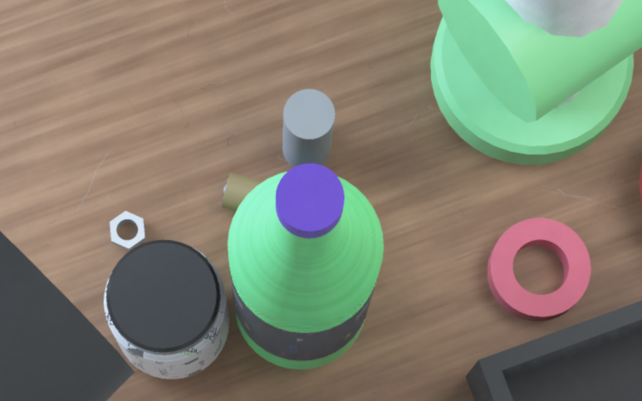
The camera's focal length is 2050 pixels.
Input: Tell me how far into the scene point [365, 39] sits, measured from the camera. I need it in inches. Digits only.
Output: 47.8
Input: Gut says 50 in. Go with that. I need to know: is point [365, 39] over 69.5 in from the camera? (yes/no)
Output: No.
